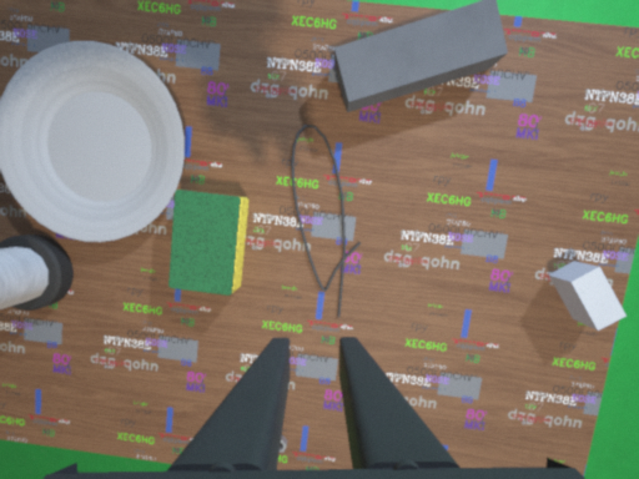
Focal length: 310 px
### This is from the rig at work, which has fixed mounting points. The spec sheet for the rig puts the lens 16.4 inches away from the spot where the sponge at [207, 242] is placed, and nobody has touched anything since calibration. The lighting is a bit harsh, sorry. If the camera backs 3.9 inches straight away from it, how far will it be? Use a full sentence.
It works out to 20.3 inches.

